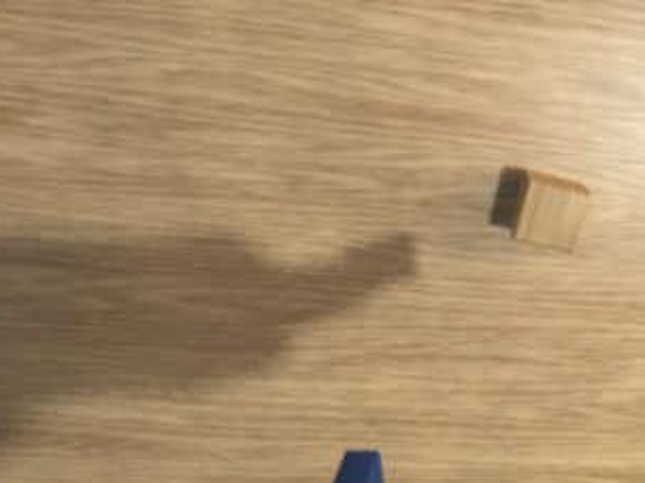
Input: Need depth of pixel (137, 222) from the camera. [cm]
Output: 32.5 cm.
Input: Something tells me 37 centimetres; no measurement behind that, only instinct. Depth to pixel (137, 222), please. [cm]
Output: Its depth is about 32.5 cm.
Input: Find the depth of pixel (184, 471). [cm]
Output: Roughly 35.8 cm from the viewpoint.
